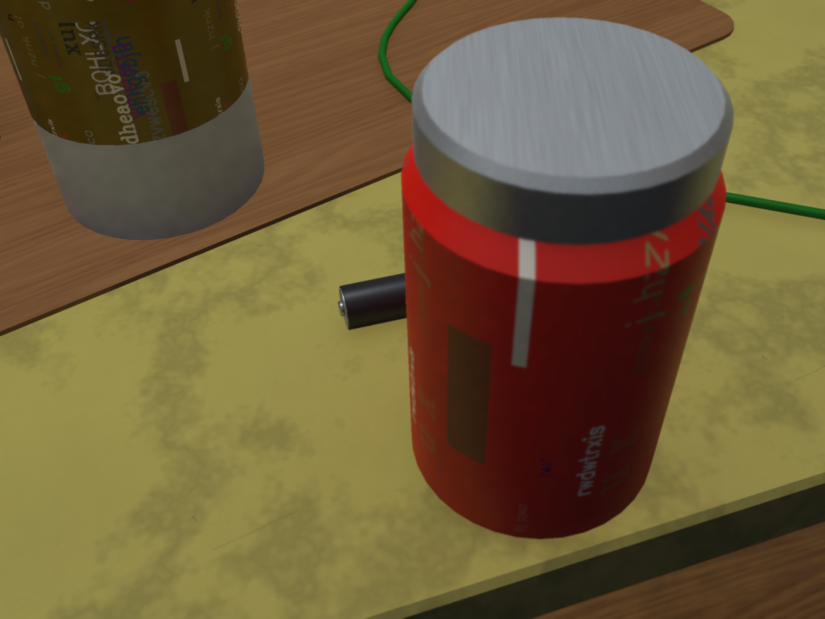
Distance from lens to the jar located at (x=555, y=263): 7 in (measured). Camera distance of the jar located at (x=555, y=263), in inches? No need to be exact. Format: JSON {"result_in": 7}
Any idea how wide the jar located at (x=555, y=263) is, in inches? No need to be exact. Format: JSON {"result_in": 3}
